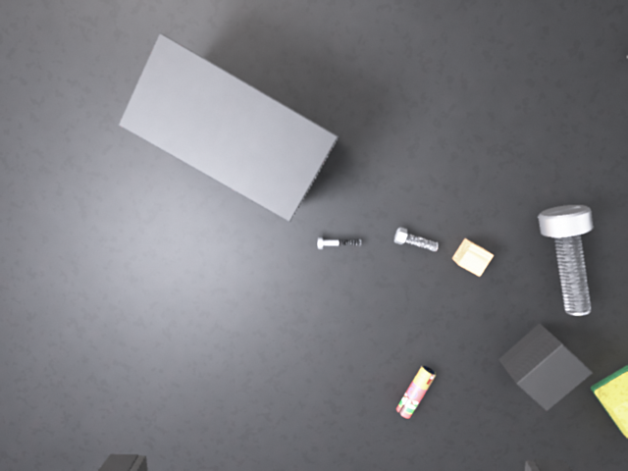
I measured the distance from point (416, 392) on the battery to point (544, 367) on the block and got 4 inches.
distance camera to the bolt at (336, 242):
14.1 inches
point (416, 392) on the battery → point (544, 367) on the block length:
4 inches
